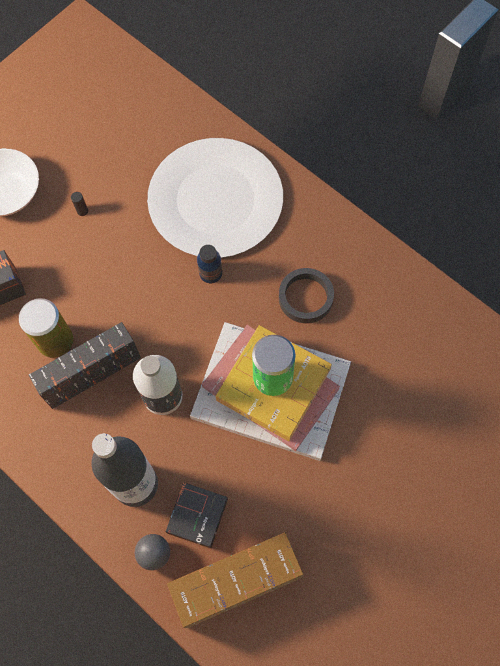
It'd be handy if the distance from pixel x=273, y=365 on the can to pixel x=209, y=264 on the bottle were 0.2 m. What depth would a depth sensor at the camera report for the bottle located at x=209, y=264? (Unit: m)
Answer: It's about 1.5 m away.
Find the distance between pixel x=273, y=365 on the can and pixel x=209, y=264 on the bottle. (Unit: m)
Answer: Approximately 0.3 m.
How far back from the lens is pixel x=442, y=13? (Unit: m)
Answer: 2.6 m or so.
